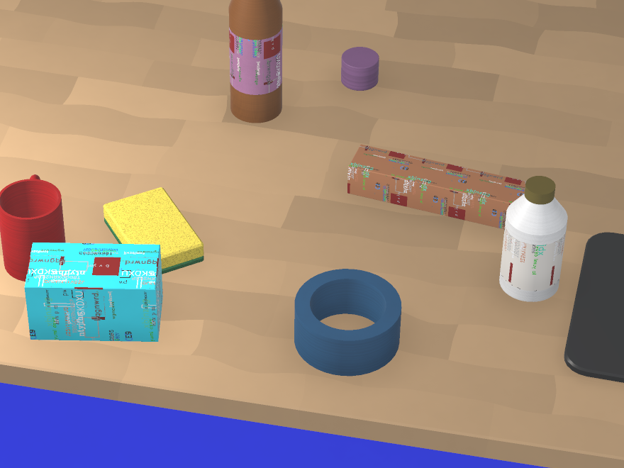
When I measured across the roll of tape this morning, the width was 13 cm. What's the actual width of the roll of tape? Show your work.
True size = 13.0 cm, as given
No estimate is needed, so the answer is 13.0 cm.
